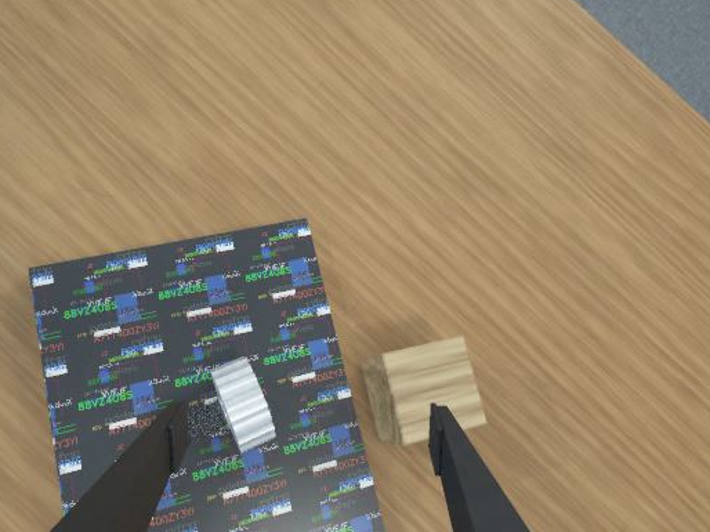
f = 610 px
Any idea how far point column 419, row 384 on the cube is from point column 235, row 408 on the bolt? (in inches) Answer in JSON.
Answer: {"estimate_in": 4}
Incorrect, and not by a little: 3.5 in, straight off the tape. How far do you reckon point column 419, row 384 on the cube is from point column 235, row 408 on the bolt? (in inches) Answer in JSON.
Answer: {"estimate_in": 3.5}
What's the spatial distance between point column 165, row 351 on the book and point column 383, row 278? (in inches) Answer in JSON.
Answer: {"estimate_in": 5}
